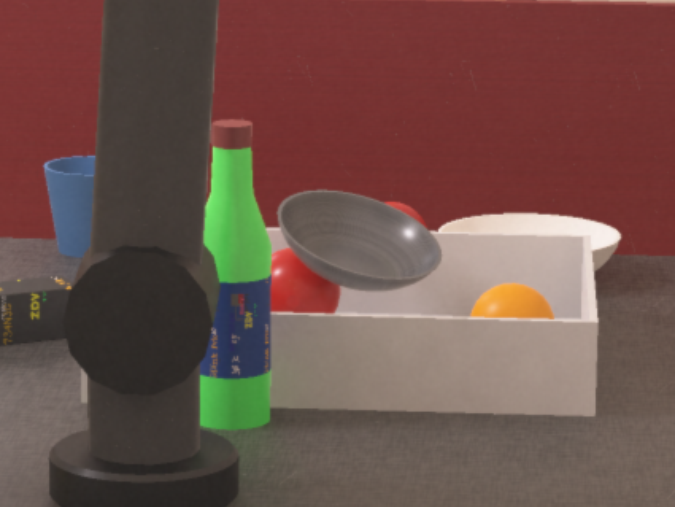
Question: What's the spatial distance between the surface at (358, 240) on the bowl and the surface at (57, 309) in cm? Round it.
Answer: 26 cm

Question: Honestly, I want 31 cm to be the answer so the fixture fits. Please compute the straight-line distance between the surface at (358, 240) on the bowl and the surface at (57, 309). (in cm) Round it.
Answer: 26 cm

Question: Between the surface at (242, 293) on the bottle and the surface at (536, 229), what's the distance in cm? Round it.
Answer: 62 cm

